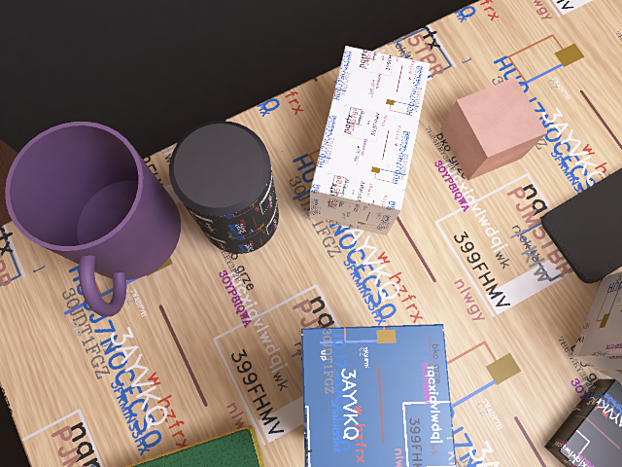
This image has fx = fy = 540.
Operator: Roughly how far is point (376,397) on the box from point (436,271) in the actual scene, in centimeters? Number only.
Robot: 22.3
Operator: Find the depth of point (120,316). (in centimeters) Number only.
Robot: 44.5
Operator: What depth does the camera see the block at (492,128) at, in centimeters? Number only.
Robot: 43.1
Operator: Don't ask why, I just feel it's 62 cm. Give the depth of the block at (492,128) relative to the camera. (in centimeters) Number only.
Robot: 43.1
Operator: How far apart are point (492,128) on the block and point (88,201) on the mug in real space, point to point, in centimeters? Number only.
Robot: 34.1
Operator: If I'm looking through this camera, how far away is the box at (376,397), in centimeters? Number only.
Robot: 25.2
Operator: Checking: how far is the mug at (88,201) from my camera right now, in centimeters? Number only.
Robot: 46.5
